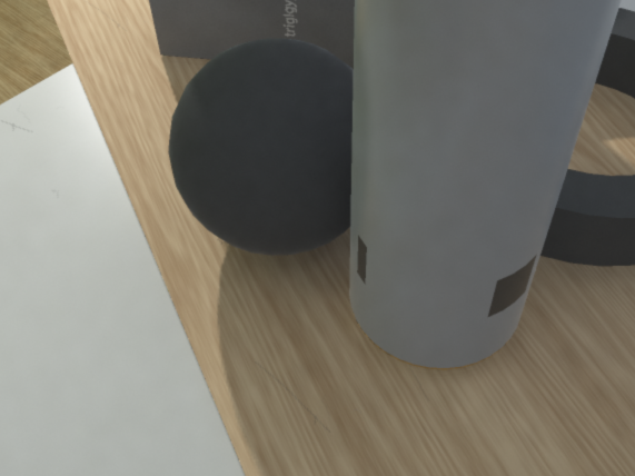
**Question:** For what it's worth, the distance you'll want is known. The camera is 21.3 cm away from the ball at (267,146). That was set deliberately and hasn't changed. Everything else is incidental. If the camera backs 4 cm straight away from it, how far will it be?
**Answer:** That would be 25.3 cm.

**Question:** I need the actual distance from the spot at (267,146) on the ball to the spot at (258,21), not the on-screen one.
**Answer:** From the spot at (267,146) on the ball to the spot at (258,21) it is 11.2 cm.

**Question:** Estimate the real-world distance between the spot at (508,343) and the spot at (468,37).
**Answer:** A string stretched from the spot at (508,343) to the spot at (468,37) would measure 12.3 cm.

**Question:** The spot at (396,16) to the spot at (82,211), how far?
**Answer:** The vector from the spot at (396,16) to the spot at (82,211) has a length of 16.6 cm.

